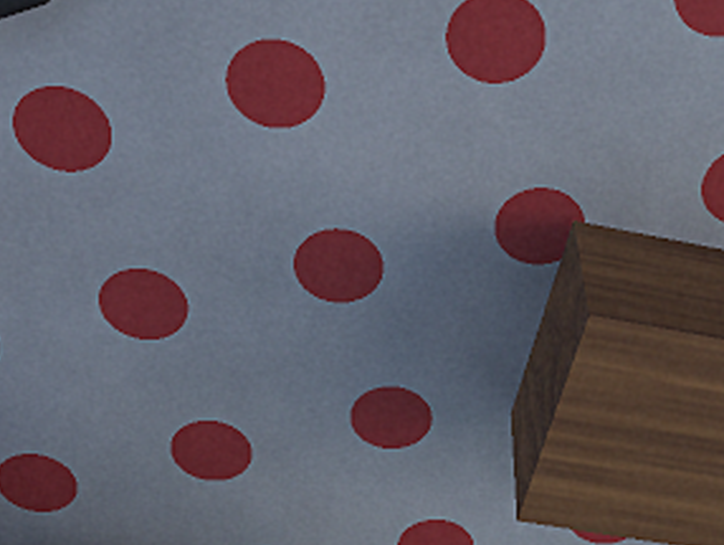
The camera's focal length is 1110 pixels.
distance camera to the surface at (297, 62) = 14 cm
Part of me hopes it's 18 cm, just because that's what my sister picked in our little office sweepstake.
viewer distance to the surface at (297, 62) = 14 cm
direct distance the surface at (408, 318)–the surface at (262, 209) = 3 cm
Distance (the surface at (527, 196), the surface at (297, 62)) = 4 cm
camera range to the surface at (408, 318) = 16 cm
